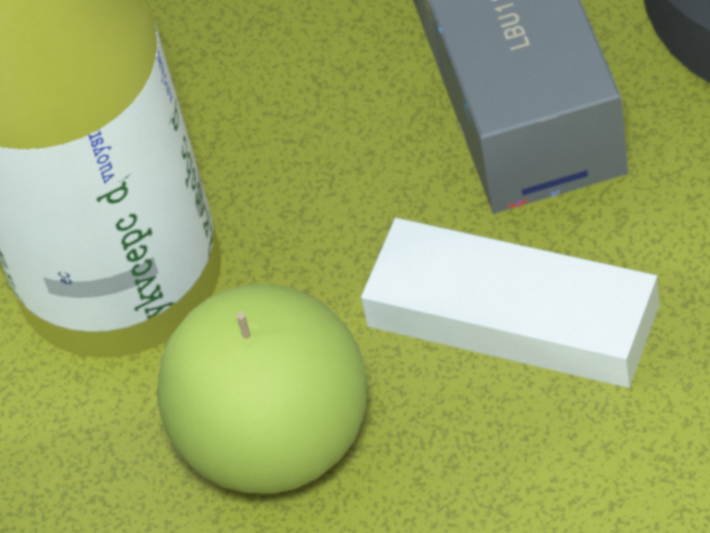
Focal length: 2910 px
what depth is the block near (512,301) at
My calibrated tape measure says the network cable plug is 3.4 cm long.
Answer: 86.6 cm
